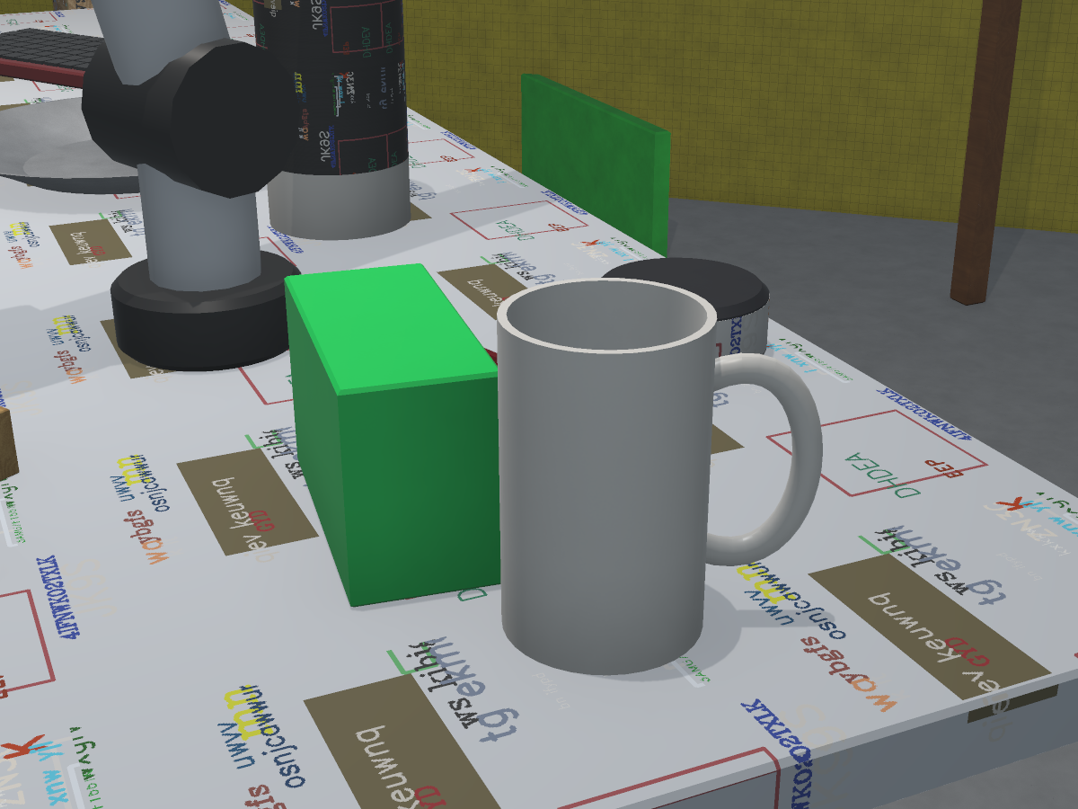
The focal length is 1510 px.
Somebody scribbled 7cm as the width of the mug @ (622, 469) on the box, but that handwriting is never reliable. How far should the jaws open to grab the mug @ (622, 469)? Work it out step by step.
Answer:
Distance from the camera ≈ 48.1 cm
Endpoints: (500, 478), (820, 472)
Size in pixels = sqrt((820 - 500)^2 + (478 - 472)^2) = 320 px
Physical size = distance from the camera * size in pixels / focal length = 48.1 * 320 / 1510 = 10.2 cm
